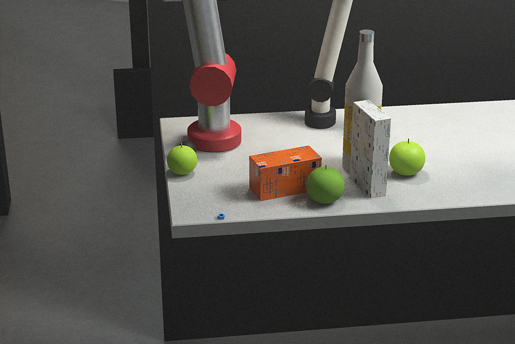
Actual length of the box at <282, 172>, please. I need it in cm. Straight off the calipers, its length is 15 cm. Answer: 15 cm.
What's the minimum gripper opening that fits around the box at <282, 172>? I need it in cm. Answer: 9 cm.
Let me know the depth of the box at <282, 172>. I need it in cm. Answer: 204 cm.
